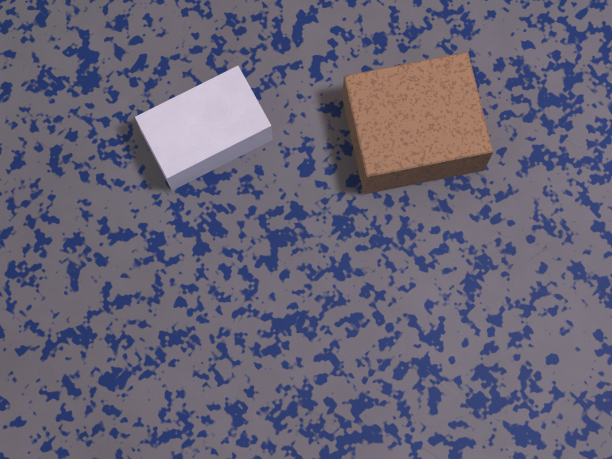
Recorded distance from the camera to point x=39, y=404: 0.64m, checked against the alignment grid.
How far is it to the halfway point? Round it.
0.32m
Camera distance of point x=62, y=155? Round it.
0.67m
